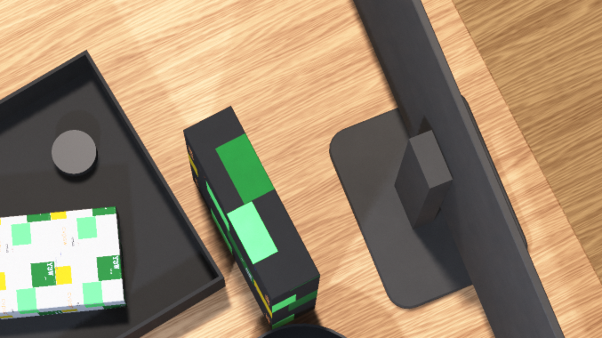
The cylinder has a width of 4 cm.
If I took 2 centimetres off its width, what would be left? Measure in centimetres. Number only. 2
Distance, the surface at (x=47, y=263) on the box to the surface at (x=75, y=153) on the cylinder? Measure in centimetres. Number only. 11
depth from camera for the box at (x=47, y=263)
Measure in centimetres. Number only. 194
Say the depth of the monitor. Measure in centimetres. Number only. 187
